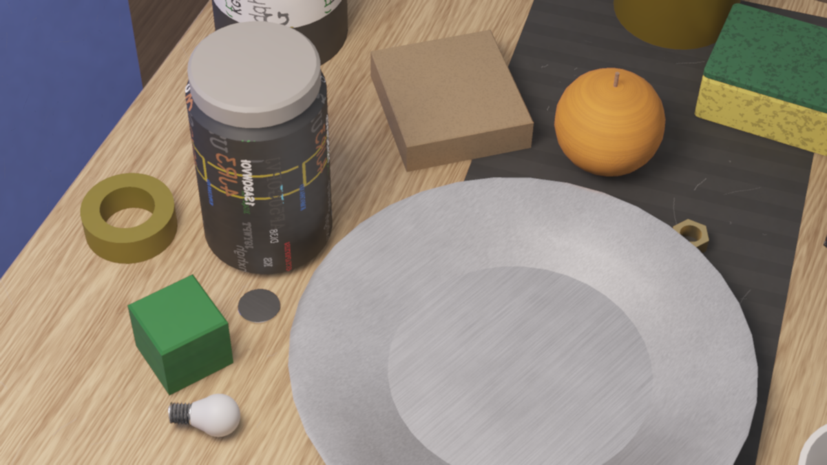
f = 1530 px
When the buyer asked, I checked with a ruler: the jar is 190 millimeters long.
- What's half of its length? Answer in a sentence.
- It works out to 95 millimeters.
